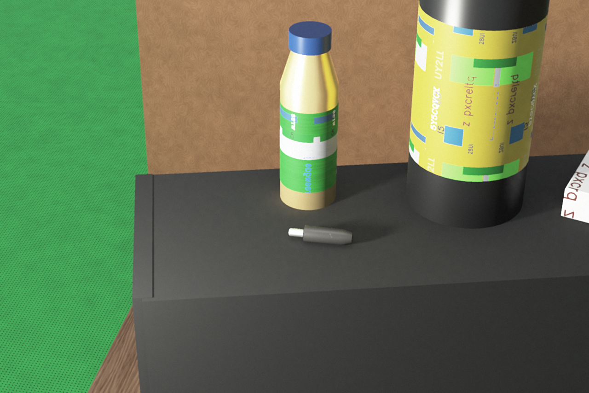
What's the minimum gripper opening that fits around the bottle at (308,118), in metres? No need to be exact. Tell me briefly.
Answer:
For the bottle at (308,118), the width is 0.04 meters.
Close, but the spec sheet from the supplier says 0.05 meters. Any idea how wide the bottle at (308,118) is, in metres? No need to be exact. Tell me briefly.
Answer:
The bottle at (308,118) has a width of 0.05 meters.
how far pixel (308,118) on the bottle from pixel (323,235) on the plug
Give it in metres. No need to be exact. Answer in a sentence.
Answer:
A straight line from pixel (308,118) on the bottle to pixel (323,235) on the plug would be 0.1 meters long.
